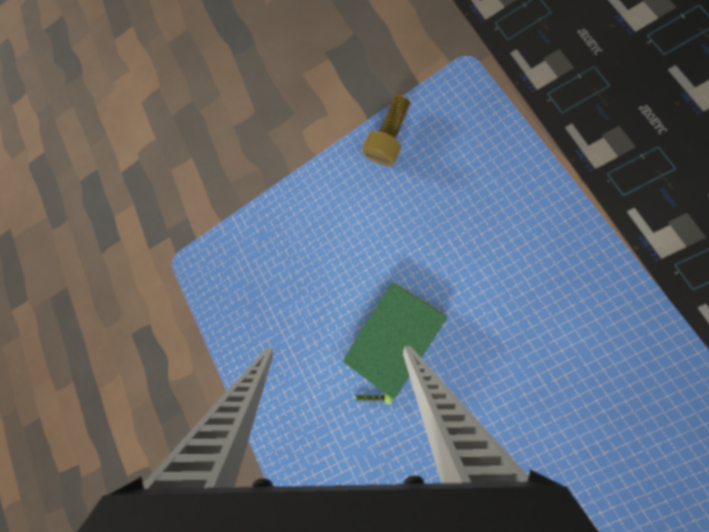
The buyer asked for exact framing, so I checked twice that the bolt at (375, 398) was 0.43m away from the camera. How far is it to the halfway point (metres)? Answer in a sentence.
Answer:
Going by the figure you gave, it's 0.215m.
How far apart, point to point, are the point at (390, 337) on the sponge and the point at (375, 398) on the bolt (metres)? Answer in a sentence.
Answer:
I get 0.092m.
